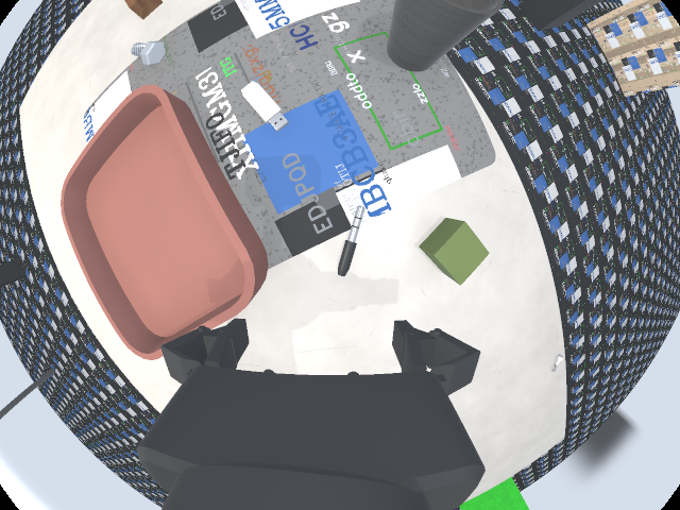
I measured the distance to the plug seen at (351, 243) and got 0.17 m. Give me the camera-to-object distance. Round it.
0.17 m
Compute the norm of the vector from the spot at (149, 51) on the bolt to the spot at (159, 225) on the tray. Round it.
About 0.15 m
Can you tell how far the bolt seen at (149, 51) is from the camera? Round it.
About 0.12 m
